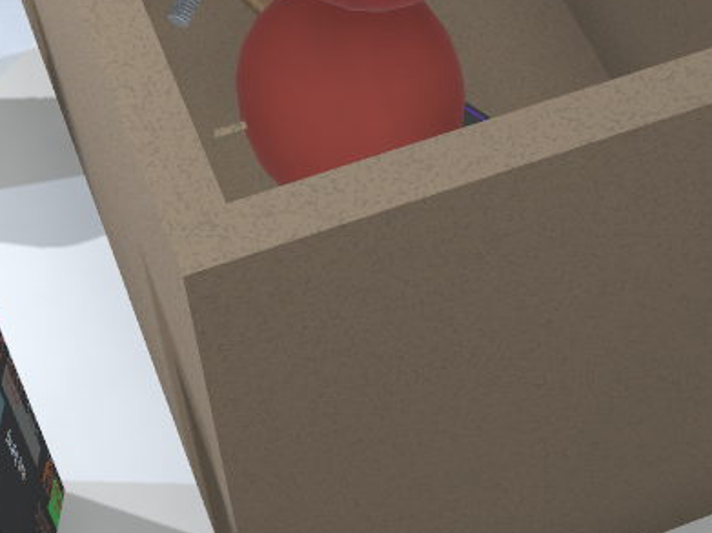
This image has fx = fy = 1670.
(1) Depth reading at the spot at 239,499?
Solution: Roughly 0.382 meters from the viewpoint.
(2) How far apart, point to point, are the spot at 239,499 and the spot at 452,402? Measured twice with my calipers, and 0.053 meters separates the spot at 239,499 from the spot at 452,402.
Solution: From what you told me, 0.053 meters.
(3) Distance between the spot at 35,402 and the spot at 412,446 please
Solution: I get 0.184 meters.
